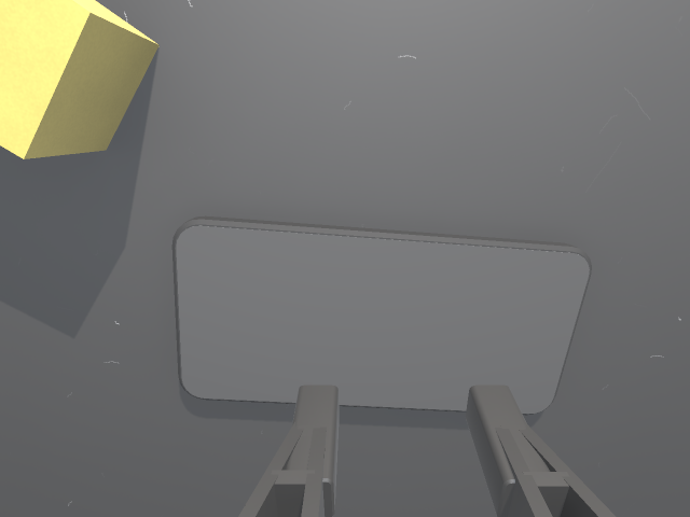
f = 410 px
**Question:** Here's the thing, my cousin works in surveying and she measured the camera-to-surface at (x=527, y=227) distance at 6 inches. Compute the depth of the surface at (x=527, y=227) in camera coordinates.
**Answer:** 6 inches

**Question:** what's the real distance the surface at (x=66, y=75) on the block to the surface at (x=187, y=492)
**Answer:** 7 inches

